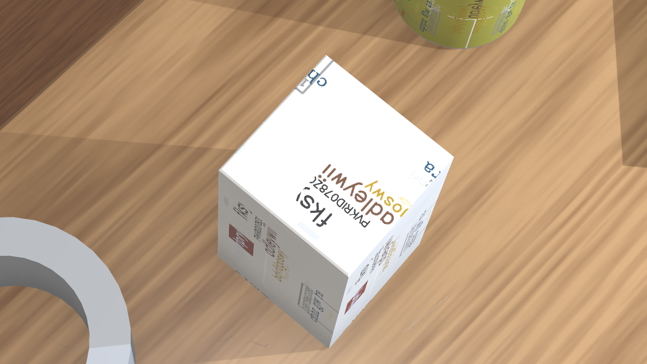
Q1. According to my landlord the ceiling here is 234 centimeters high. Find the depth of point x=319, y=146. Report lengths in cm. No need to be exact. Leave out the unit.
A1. 67

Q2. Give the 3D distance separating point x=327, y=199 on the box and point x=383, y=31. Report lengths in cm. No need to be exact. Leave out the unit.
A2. 18

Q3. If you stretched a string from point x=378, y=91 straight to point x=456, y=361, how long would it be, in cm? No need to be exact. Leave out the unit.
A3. 14

